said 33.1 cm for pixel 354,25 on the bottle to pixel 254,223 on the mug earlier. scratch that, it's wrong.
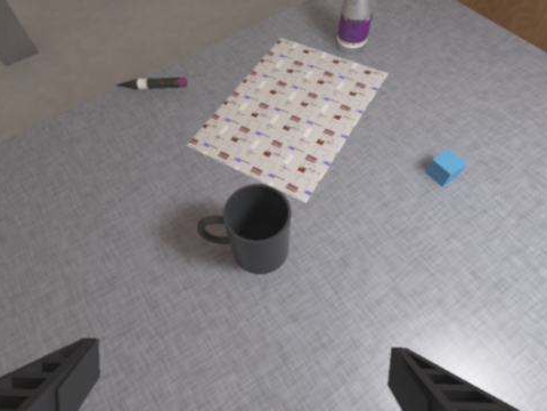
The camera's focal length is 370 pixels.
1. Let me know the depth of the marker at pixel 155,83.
63.2 cm
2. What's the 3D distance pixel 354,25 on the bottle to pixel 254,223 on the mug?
38.1 cm
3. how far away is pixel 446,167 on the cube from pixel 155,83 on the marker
47.4 cm
